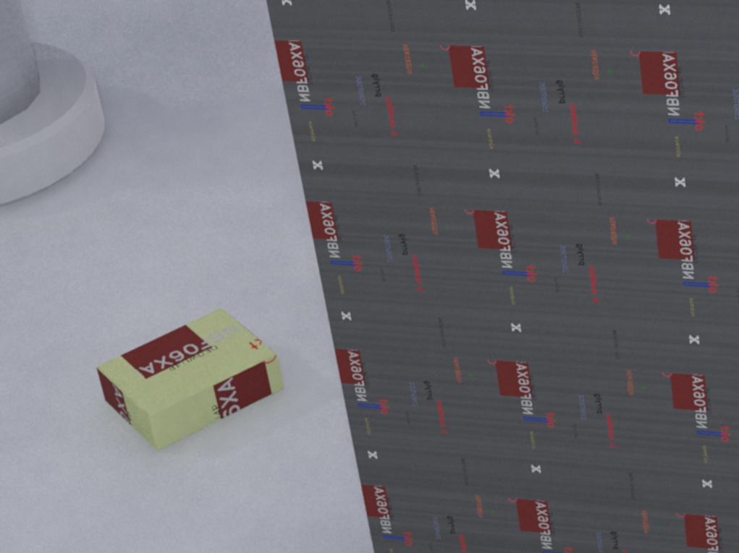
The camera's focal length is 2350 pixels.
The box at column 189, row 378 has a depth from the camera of 43.4 inches.
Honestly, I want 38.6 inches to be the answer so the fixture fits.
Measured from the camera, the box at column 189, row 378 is 43.4 inches away.
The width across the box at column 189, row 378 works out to 3 inches.
